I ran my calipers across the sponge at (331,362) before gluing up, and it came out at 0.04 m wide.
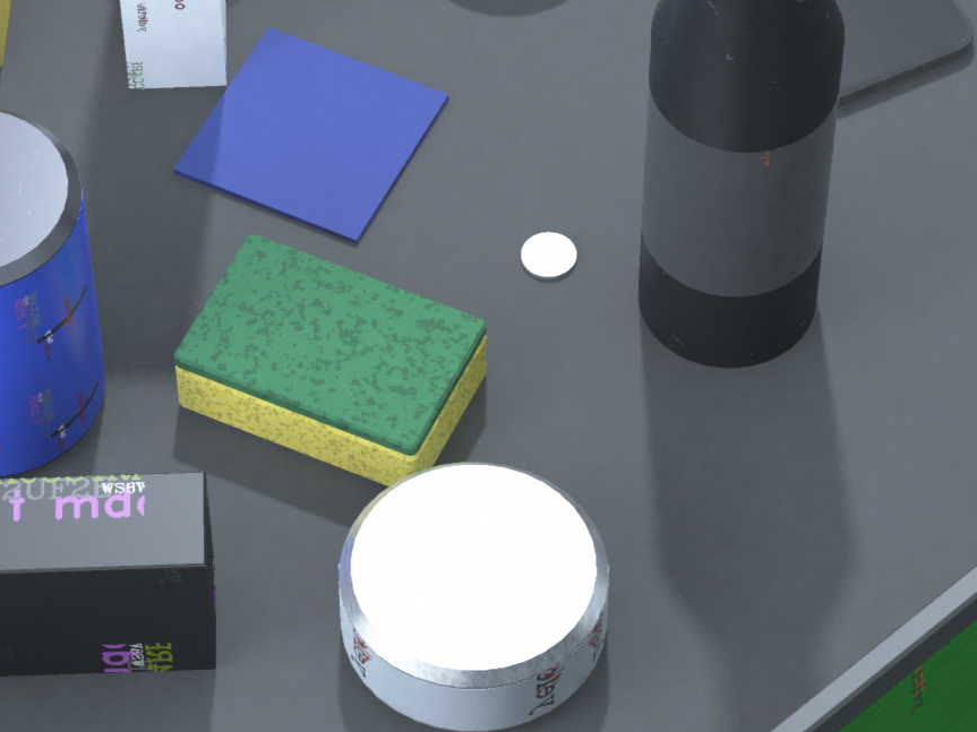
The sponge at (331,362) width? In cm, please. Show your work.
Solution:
Physical span: about 4.0 cm (as stated)
No estimate is needed, so the answer is 4.0 cm.
